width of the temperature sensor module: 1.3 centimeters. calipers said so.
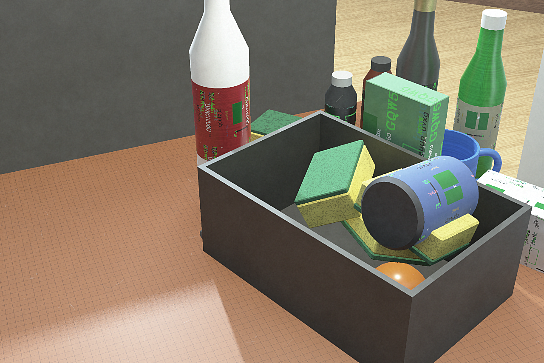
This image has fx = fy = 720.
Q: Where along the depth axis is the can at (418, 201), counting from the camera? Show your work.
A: Physical size ≈ 6.6 cm
Endpoints: (403, 169), (434, 229)
Apparent size = √((434 - 403)² + (229 - 169)²) = 68 px
Depth = focal length × physical size / apparent size = 720 × 6.6 / 68 = 69.9 cm
